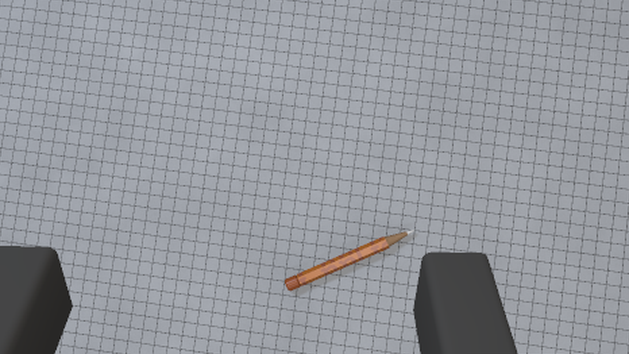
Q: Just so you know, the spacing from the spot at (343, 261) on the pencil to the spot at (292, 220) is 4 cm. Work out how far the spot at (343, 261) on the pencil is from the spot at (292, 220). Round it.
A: The direct distance between the spot at (343, 261) on the pencil and the spot at (292, 220) works out to 4 cm.
